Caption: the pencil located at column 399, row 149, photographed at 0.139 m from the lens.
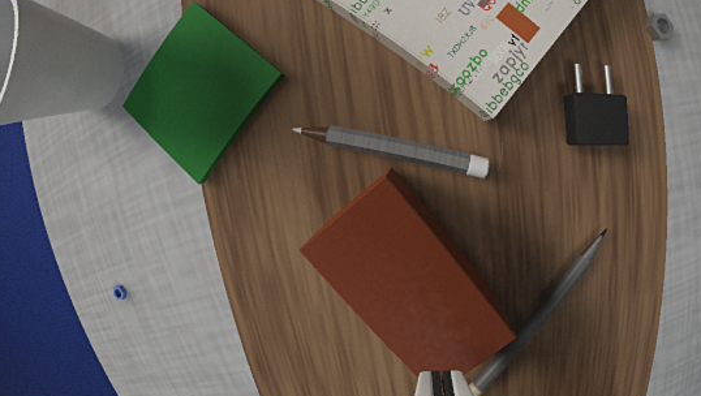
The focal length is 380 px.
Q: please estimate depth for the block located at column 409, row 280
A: 0.107 m
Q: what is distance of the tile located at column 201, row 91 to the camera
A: 0.149 m
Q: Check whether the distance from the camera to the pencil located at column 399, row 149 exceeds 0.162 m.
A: no
